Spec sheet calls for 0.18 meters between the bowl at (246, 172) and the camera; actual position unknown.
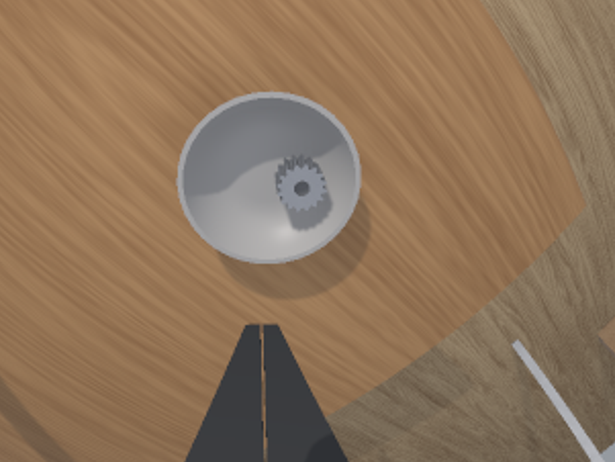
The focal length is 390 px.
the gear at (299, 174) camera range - 0.199 meters.
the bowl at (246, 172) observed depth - 0.216 meters.
